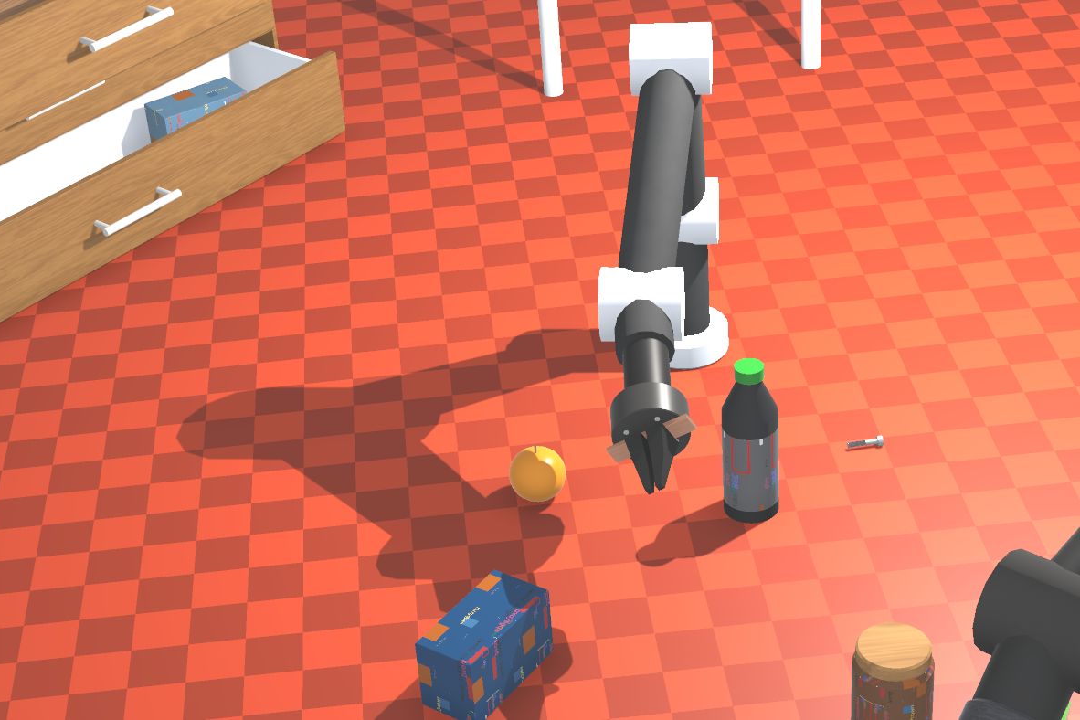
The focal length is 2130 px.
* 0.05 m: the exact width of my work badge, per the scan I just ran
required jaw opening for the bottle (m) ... 0.06
